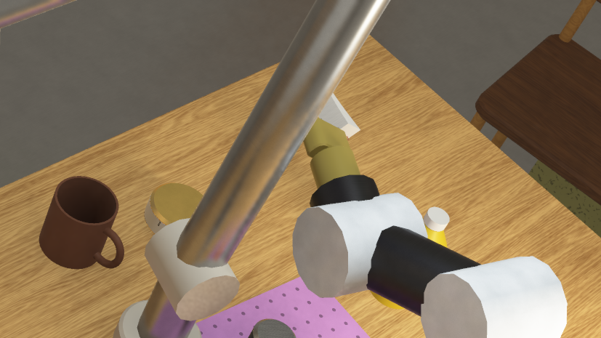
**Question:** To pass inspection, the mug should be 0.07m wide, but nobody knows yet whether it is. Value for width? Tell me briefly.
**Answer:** In reality, the mug is 0.09m wide.

